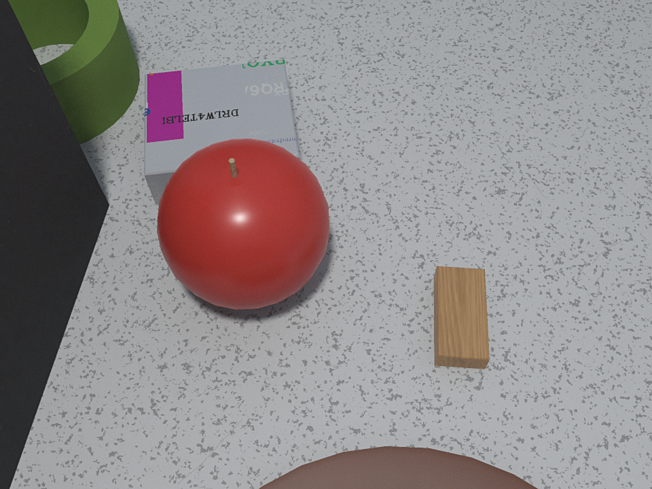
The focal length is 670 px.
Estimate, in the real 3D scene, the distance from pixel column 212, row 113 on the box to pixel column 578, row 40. About 24.3cm, straight-line.
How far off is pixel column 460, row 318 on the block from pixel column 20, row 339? Estimated: 19.7cm.
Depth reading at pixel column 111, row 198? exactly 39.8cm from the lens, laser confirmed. 39.8cm from the camera.
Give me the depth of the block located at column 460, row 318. 33.9cm.
